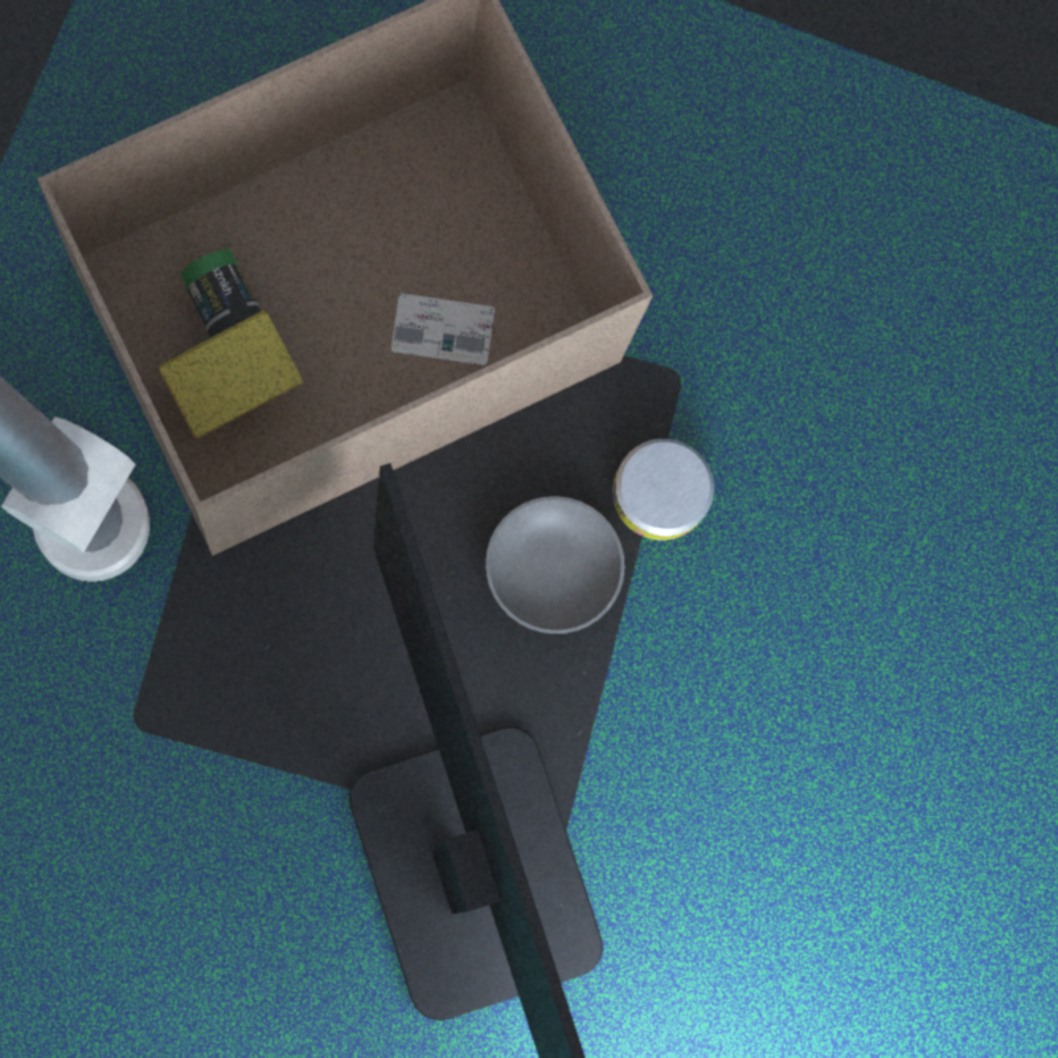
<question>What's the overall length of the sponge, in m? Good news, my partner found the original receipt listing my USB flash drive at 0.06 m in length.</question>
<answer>I make the sponge about 0.1 m.</answer>
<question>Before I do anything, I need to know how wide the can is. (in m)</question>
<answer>I'd say 0.09 m.</answer>
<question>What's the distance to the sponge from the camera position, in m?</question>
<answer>1.97 m or so.</answer>
